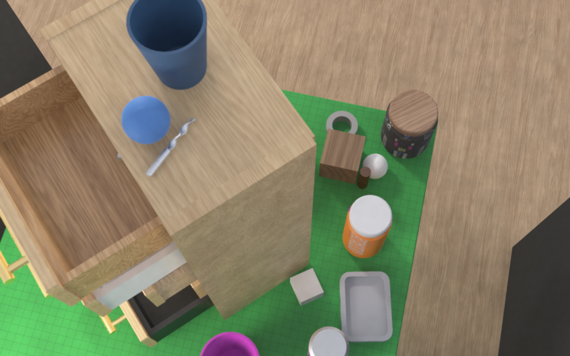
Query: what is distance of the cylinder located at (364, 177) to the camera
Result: The depth at the cylinder located at (364, 177) is 1.1 meters.
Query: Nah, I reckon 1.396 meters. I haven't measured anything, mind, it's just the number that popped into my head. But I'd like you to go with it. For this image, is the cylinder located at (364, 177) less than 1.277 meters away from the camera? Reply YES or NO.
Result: YES
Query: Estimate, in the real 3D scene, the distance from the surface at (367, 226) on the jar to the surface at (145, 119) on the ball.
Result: A string stretched from the surface at (367, 226) on the jar to the surface at (145, 119) on the ball would measure 0.458 meters.
